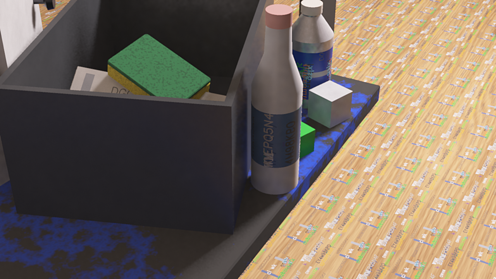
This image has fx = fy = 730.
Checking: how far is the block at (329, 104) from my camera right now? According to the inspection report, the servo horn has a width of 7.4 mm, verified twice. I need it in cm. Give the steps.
Actual size ≈ 6.1 cm
Edge pixels: (308, 102), (351, 106)
Size in pixels = sqrt((351 - 308)^2 + (106 - 102)^2) = 43 px
Distance from the camera = focal length * actual size / size in pixels = 730 * 6.1 / 43 = 103.6 cm
